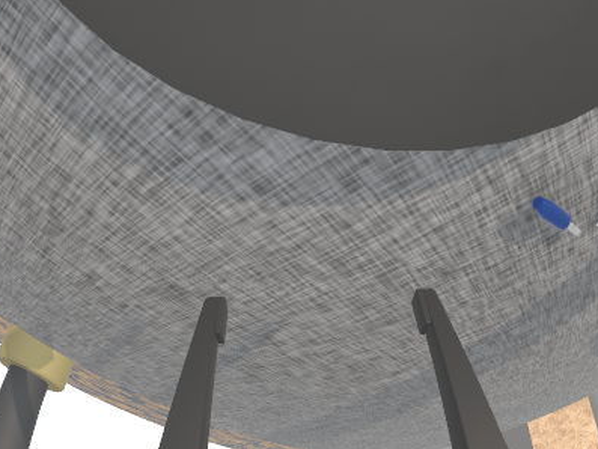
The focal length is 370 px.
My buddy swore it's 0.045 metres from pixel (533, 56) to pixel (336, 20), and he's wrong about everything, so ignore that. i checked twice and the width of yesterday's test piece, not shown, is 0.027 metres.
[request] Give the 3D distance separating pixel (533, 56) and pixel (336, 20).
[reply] 0.06 metres.
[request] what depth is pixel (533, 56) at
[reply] 0.085 metres.
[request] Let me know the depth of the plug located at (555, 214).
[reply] 0.134 metres.
